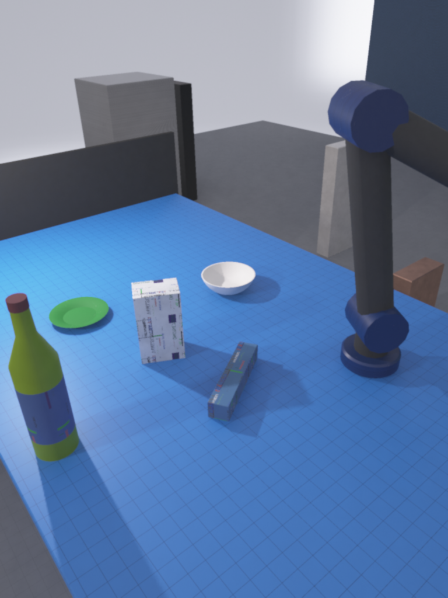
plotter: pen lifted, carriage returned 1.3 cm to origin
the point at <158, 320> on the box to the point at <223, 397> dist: 21.6 cm
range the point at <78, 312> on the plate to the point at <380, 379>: 73.4 cm
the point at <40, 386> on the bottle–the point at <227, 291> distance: 60 cm
